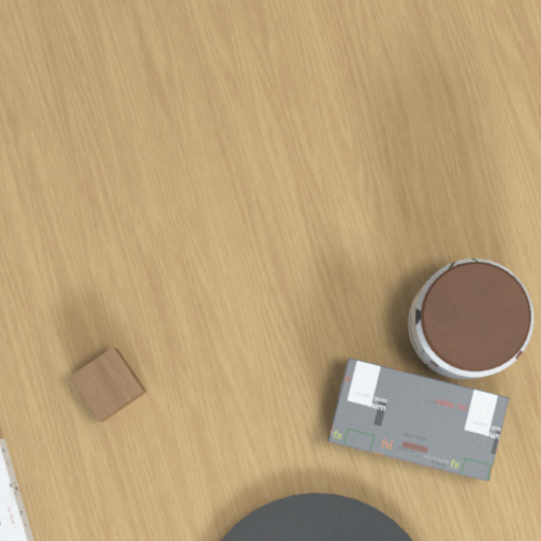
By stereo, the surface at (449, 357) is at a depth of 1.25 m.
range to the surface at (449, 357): 1.25 m
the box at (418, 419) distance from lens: 1.3 m
